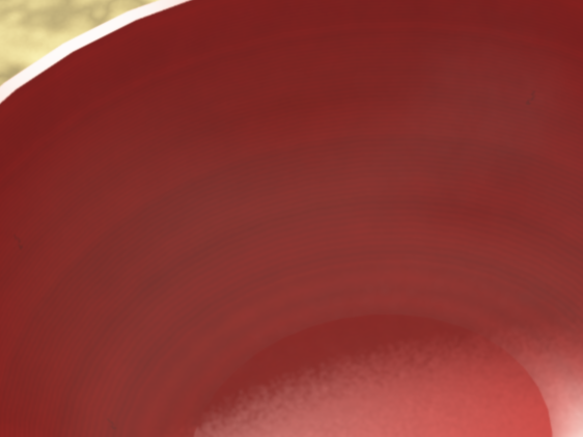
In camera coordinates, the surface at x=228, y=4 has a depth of 47.7 centimeters.
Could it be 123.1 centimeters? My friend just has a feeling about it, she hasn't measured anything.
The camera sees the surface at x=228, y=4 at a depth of 47.7 centimeters.
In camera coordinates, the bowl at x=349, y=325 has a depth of 47.3 centimeters.
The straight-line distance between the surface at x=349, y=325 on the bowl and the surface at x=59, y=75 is 7.2 centimeters.
